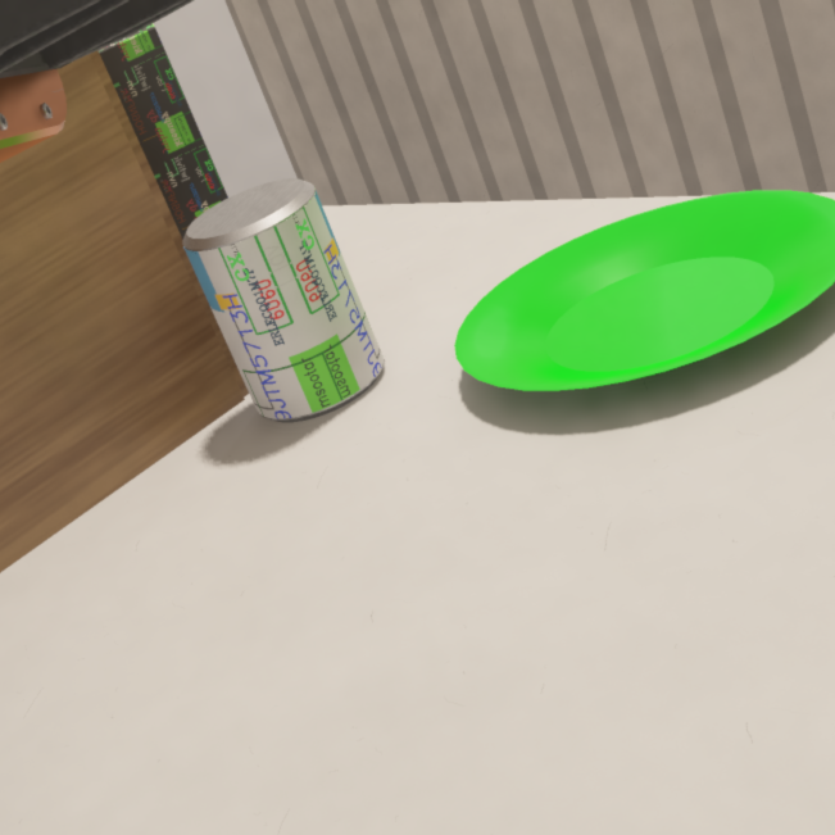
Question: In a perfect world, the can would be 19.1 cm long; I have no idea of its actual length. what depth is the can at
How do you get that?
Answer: Physical span: about 12.3 cm
Endpoints: (239, 194), (328, 412)
Apparent span = sqrt((328 - 239)^2 + (412 - 194)^2) = 235 px
Focal length: about 1560 px
Distance = focal length * physical span / apparent span = 1560 * 12.3 / 235 = 81.7 cm
